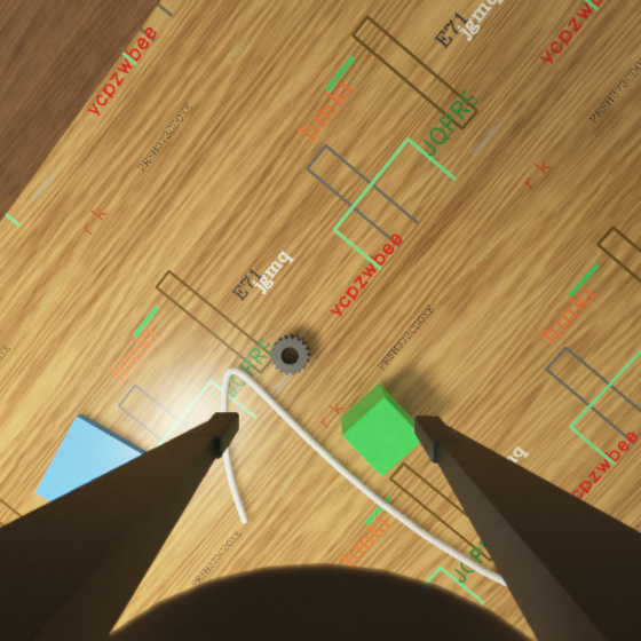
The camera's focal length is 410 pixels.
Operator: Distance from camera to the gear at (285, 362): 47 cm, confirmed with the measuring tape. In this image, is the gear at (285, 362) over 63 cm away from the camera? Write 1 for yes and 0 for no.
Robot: 0
